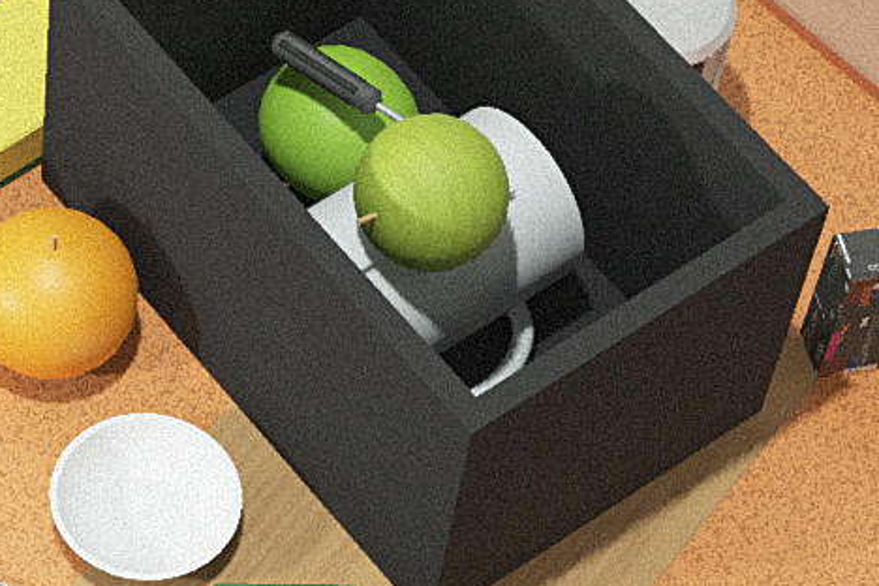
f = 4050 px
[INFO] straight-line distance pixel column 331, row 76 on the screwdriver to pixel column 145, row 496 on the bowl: 0.7 feet.
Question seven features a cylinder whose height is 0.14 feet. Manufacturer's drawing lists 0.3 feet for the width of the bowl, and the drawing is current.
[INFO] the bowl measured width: 0.3 feet.
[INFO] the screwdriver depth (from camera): 6.5 feet.
